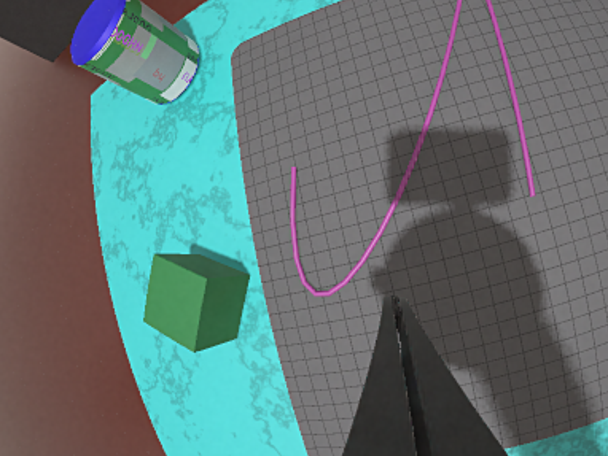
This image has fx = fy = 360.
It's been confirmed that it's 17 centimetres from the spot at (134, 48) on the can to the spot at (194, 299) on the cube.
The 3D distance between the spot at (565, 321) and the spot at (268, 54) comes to 26.1 centimetres.
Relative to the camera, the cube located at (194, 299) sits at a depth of 19.8 centimetres.
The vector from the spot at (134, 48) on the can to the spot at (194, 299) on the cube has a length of 17 centimetres.
